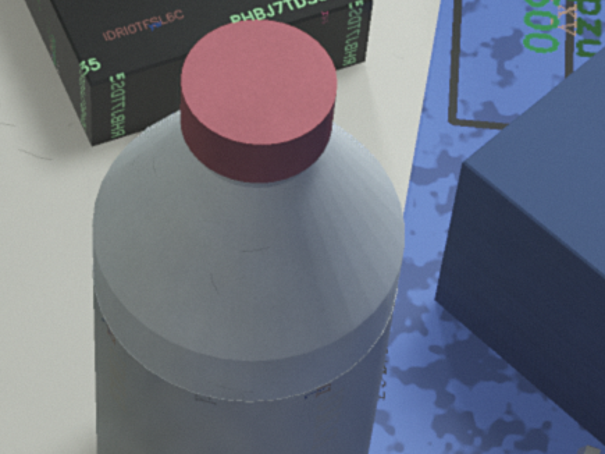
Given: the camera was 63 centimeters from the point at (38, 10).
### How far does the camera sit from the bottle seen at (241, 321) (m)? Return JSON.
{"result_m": 0.454}

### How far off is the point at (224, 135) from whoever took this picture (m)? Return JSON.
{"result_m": 0.428}

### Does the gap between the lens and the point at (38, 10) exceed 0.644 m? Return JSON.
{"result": false}

